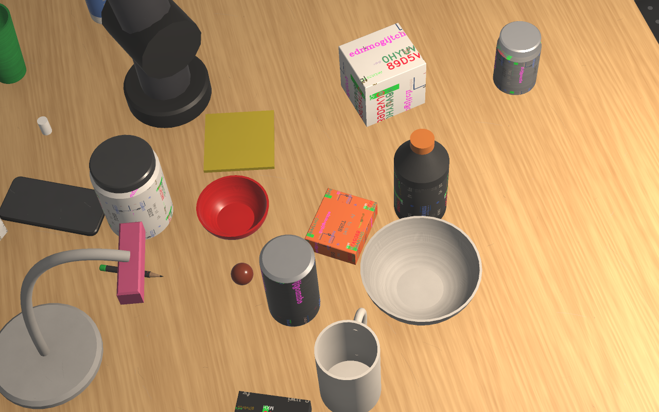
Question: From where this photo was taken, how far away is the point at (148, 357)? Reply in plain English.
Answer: The distance from the camera to the point at (148, 357) is 1.38 m.

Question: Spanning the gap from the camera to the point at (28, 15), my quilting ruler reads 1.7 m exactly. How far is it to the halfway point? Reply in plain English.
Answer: It works out to 0.85 m.

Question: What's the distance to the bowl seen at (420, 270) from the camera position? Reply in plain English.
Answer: Measured from the camera, the bowl seen at (420, 270) is 1.42 m away.

